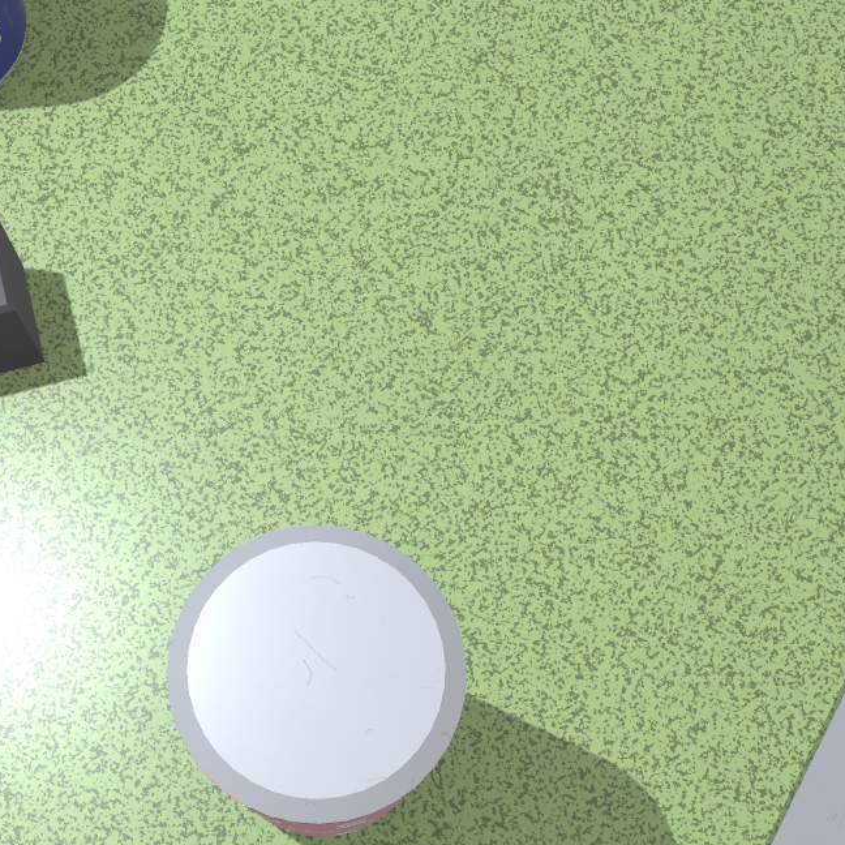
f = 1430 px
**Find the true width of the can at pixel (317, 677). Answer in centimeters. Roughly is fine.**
5

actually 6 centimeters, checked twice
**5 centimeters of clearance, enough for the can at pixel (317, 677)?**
No

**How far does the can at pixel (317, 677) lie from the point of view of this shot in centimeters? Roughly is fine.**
29

